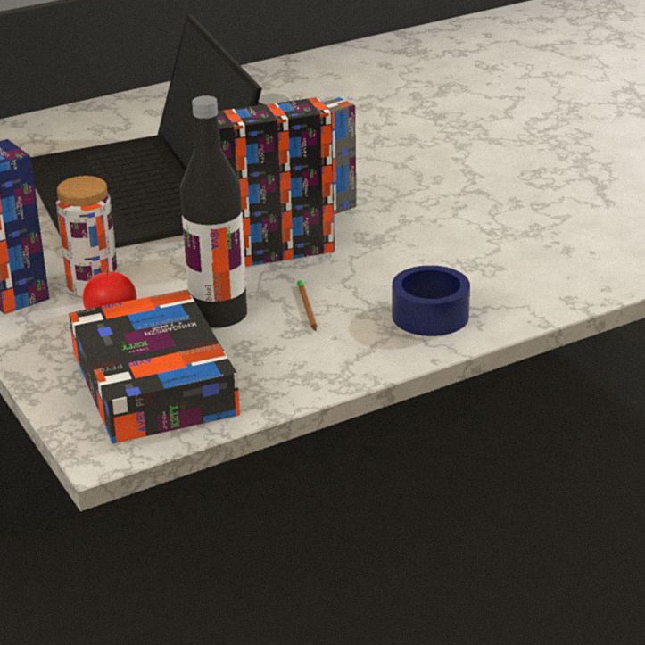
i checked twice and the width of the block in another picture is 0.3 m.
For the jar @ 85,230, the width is 0.07 m.
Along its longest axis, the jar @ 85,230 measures 0.13 m.
